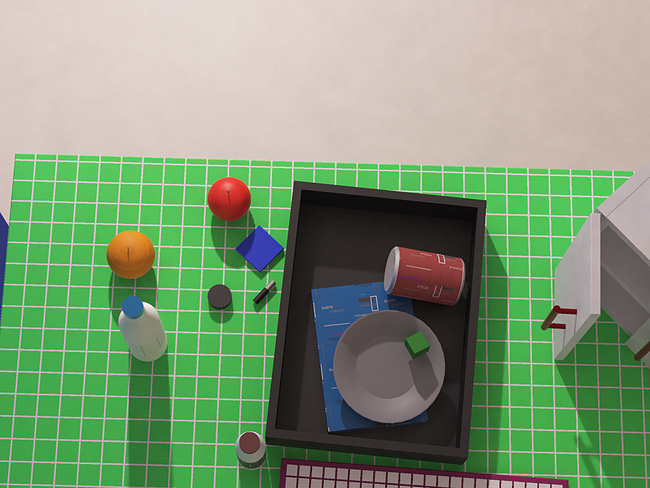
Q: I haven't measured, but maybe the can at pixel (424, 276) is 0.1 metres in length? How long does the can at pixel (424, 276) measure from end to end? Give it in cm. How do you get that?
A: Depth: about 223.1 cm
Edges: (386, 269), (463, 283)
Apparent span = sqrt((463 - 386)^2 + (283 - 269)^2) = 78 px
Focal length: about 1470 px
Physical span = depth * apparent span / focal length = 223.1 * 78 / 1470 = 11.8 cm
